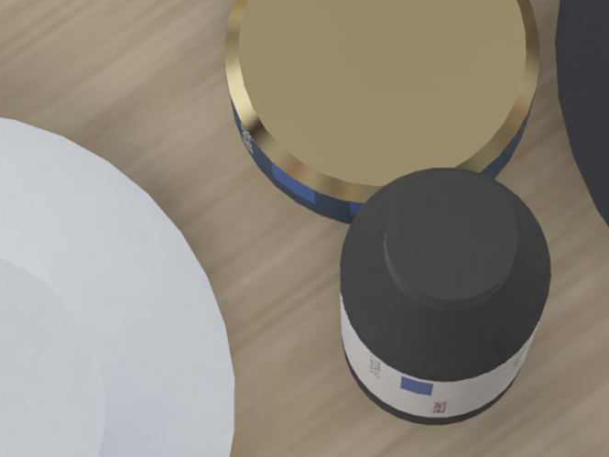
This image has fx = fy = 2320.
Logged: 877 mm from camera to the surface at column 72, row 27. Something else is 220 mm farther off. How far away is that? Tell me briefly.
Going by the figure you gave, it's 1097 mm.
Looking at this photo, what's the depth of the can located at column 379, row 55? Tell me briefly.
823 mm.
